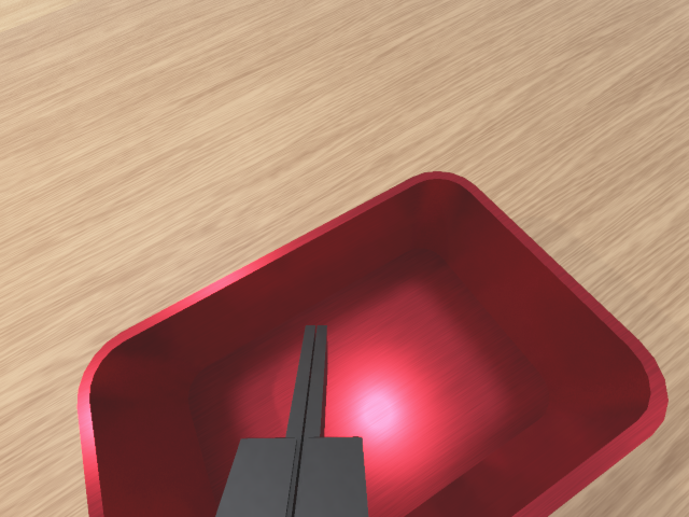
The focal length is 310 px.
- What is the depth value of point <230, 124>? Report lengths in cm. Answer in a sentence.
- In camera coordinates, point <230, 124> has a depth of 32 centimetres.
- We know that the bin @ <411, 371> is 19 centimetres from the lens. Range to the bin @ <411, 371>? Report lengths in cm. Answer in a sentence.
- Measured from the camera, the bin @ <411, 371> is 19 centimetres away.
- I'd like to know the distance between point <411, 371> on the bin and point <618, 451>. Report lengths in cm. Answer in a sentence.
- In the real scene, point <411, 371> on the bin and point <618, 451> are separated by 10 centimetres, point to point.
